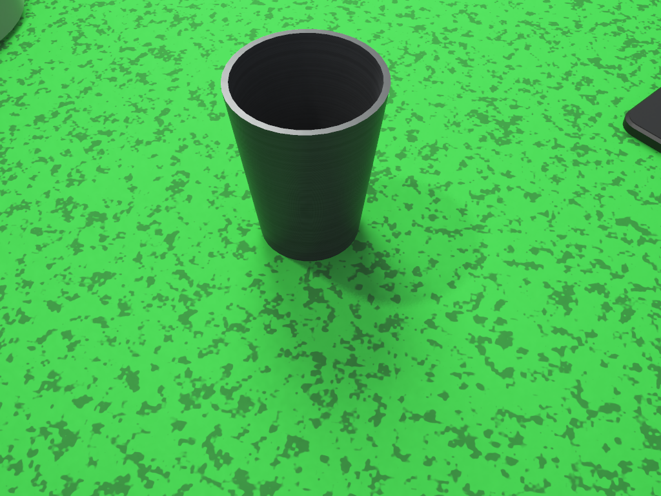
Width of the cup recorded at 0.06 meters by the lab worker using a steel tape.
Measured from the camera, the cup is 0.305 meters away.
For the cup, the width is 0.06 meters.
